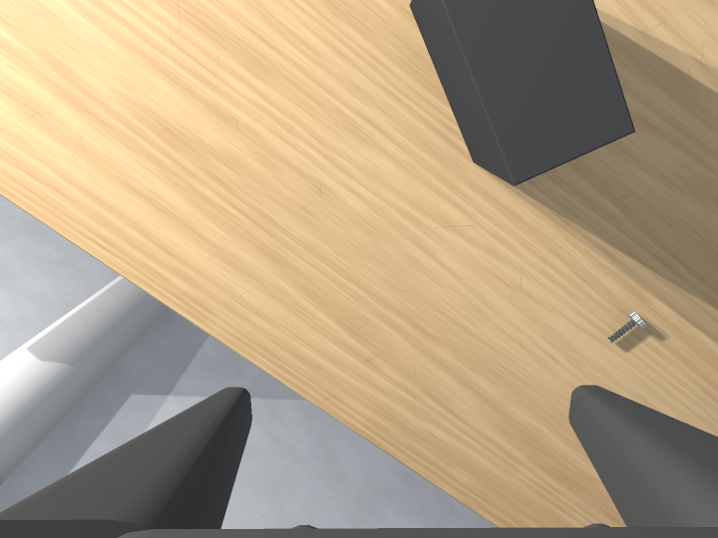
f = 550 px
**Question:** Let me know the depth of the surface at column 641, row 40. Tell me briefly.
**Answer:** Maybe 310 mm.

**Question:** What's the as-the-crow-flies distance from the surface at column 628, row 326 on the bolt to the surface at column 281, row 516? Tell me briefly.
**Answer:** 504 mm or so.

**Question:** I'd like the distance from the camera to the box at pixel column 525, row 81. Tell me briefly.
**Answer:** The depth is 225 mm.

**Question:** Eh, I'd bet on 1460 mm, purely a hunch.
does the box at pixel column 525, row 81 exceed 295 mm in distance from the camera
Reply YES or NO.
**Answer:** NO

